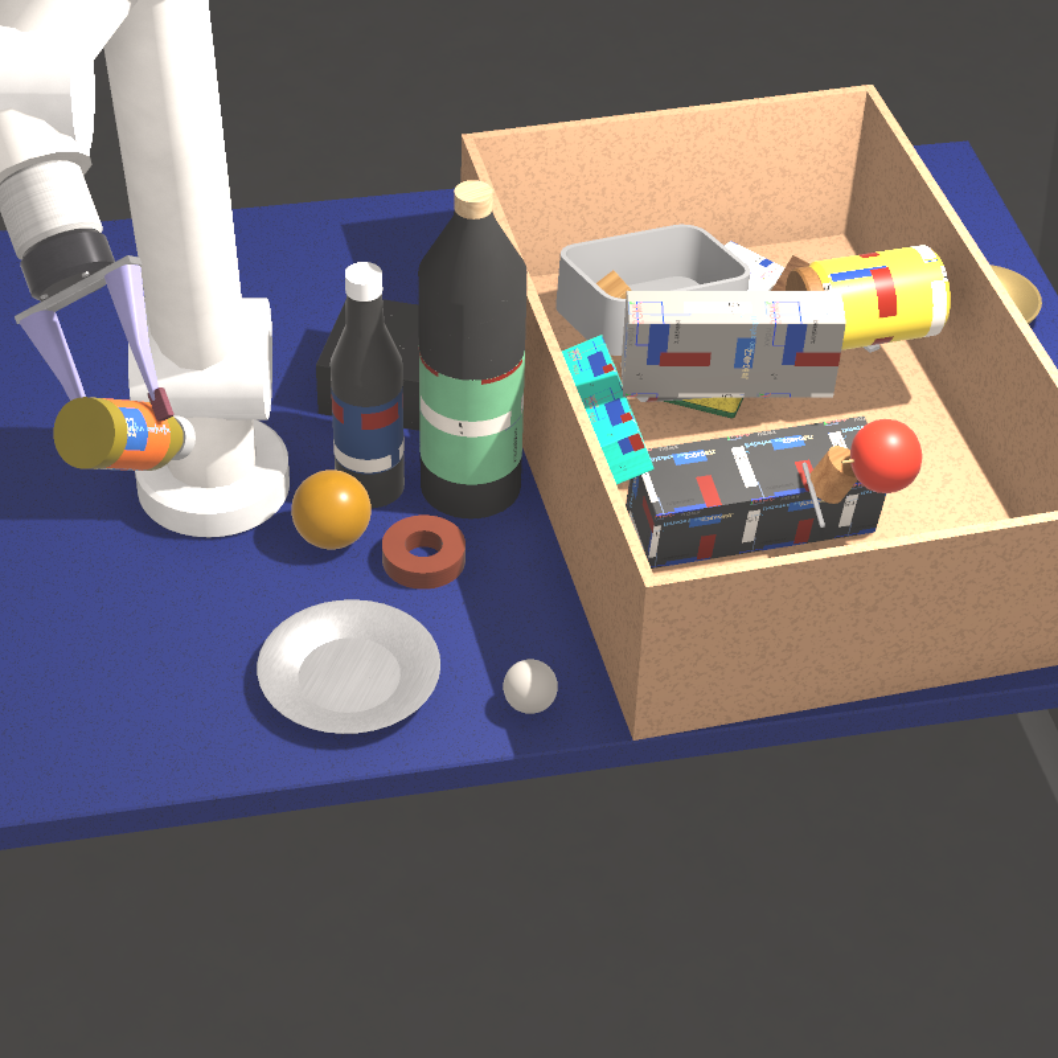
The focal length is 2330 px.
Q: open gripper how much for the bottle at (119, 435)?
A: 4 centimeters
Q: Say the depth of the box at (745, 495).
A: 192 centimeters
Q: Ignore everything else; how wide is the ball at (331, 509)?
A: 7 centimeters
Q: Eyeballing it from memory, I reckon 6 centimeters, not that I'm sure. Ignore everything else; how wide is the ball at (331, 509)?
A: 7 centimeters
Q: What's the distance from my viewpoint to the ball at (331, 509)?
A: 193 centimeters
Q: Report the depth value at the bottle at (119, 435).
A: 146 centimeters
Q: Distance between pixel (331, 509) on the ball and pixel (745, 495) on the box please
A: 34 centimeters
